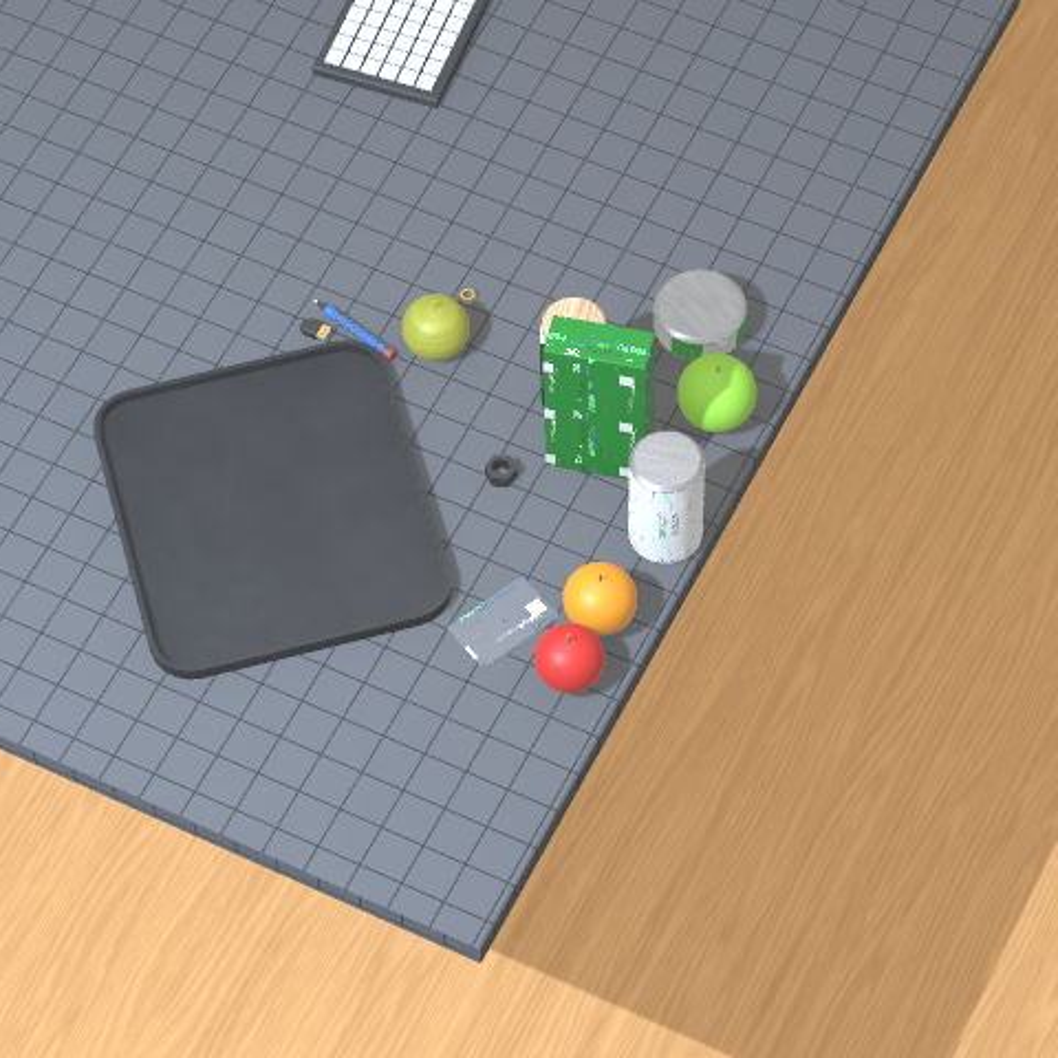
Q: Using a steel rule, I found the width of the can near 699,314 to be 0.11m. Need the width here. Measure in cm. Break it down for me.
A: Physical span: about 11.0 cm, as given
There's nothing to calculate: the width is 11.0 cm.
